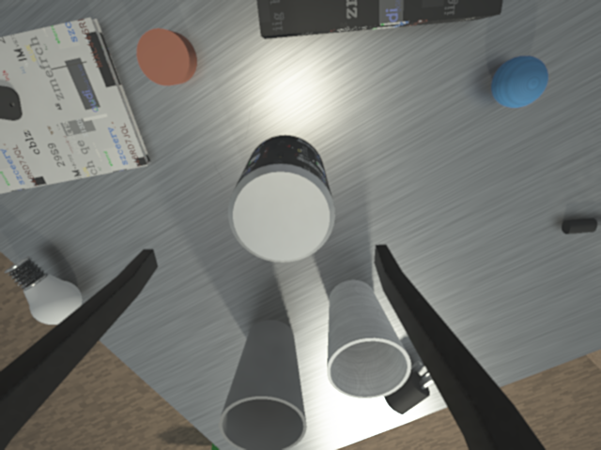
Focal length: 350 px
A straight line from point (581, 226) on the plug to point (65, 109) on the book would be 500 millimetres long.
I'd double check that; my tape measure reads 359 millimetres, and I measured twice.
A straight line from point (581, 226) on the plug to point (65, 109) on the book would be 359 millimetres long.
